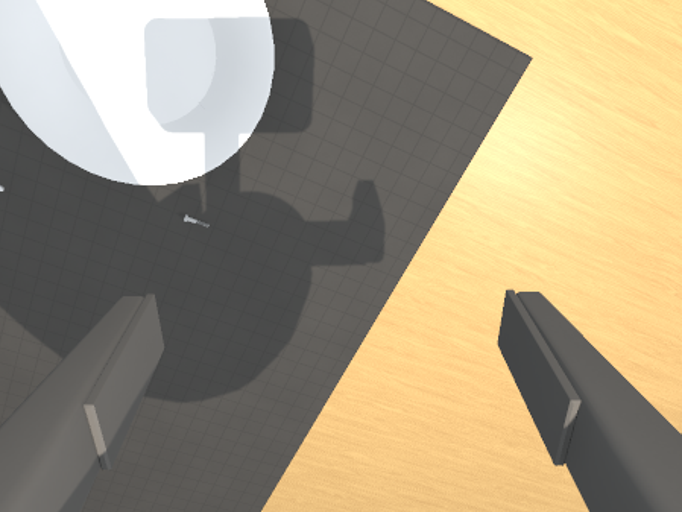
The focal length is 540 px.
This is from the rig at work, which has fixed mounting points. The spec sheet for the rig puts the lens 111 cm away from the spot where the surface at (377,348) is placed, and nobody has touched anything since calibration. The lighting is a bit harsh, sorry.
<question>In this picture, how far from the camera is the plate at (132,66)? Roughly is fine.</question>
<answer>28 cm</answer>
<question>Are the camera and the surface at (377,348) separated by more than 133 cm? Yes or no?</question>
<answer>no</answer>
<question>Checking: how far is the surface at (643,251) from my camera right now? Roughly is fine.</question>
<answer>106 cm</answer>
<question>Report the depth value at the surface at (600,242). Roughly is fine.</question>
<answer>104 cm</answer>
